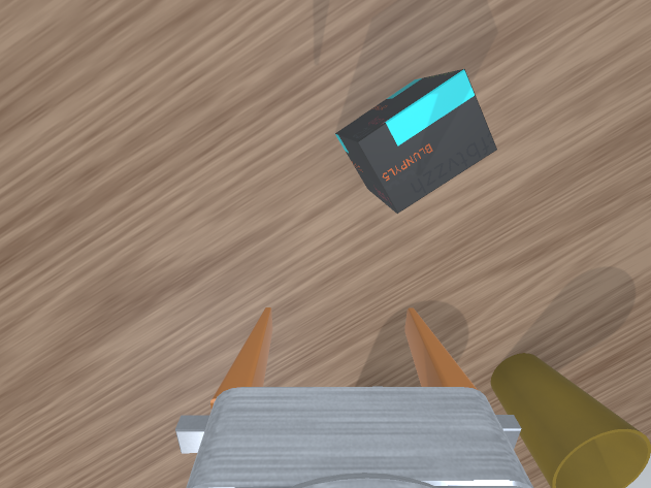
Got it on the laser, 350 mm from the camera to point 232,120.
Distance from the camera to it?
350 mm

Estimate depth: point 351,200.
approx. 397 mm

